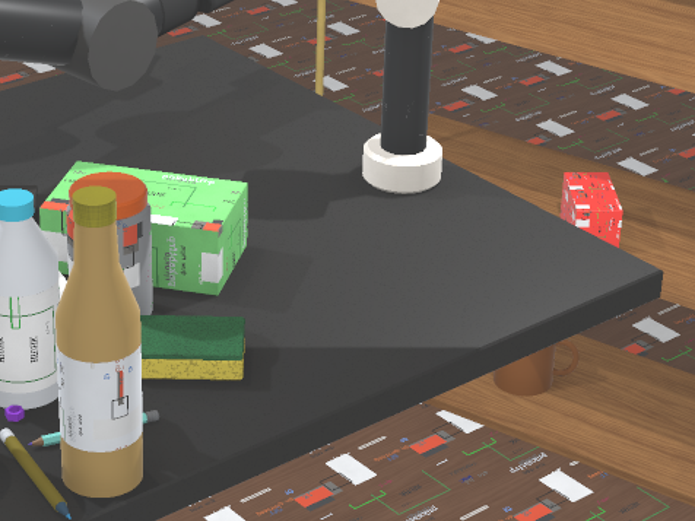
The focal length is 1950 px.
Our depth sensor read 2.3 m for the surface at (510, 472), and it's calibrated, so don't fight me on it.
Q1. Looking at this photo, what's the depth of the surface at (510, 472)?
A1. 2.3 m

